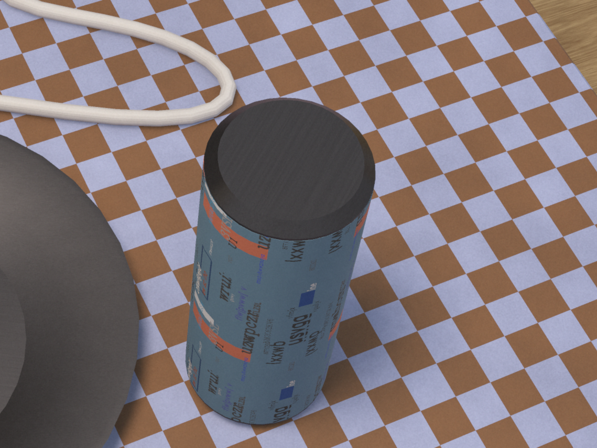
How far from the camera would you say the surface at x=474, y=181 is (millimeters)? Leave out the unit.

646

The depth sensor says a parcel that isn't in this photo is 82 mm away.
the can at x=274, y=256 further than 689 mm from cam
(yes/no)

no

